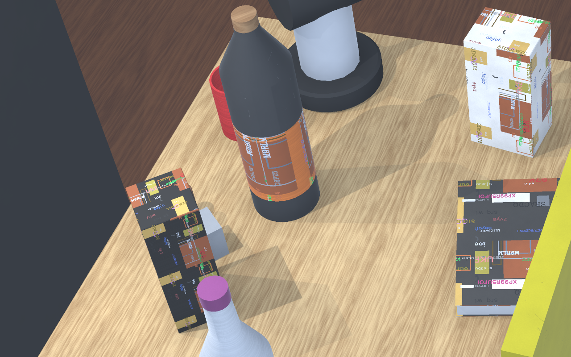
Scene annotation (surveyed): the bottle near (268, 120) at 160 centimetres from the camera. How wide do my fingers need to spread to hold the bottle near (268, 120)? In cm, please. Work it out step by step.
Distance from the camera: about 160.0 cm, as given
Edge pixels: (232, 121), (301, 105)
Apparent span = sqrt((301 - 232)^2 + (121 - 105)^2) = 71 px
Focal length: about 1310 px
True span = distance from the camera * apparent span / focal length = 160.0 * 71 / 1310 = 8.7 cm
